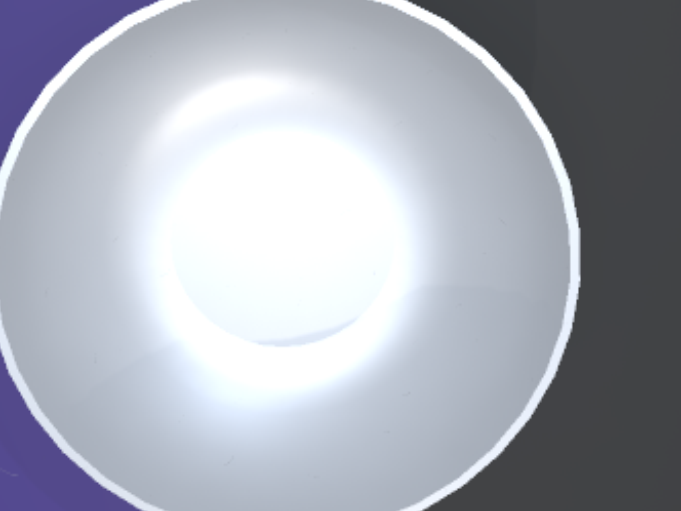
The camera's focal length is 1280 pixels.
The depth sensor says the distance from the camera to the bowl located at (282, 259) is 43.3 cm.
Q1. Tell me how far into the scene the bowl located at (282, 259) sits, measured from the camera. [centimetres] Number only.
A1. 43.3

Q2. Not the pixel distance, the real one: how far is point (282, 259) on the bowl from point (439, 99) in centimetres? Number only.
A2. 7.7

